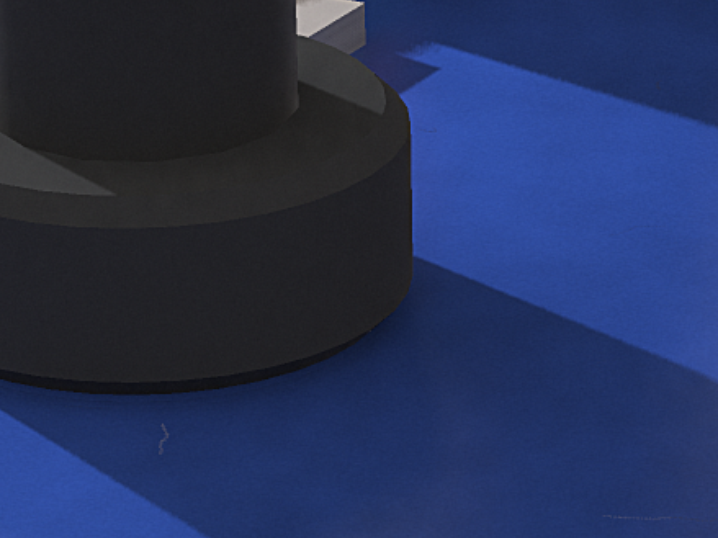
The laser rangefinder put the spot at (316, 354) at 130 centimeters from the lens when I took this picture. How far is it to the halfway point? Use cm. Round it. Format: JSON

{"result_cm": 65}

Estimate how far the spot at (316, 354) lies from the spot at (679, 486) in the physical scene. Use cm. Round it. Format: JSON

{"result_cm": 9}

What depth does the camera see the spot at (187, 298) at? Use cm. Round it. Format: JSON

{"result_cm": 128}

